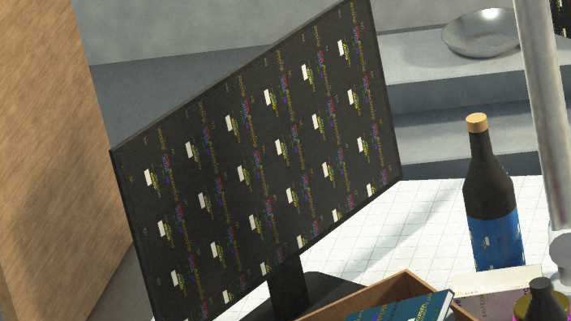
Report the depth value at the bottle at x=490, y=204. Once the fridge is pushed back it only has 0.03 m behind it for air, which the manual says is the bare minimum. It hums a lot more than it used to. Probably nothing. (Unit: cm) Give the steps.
Physical size ≈ 7.2 cm
Edges: (463, 195), (512, 187)
Size in pixels = √((512 − 463)² + (195 − 187)²) = 50 px
Focal length ≈ 2090 px
Depth = focal length × physical size / size in pixels = 2090 × 7.2 / 50 = 301.0 cm
